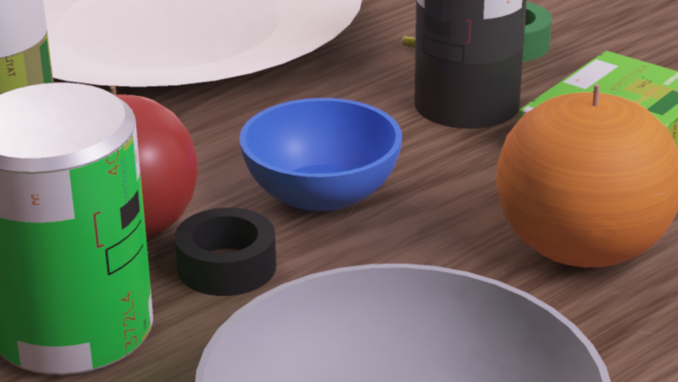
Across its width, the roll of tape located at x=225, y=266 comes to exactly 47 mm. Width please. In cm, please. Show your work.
Physical size = 4.7 cm (from the question)
There's nothing to calculate: the width is 4.7 cm.
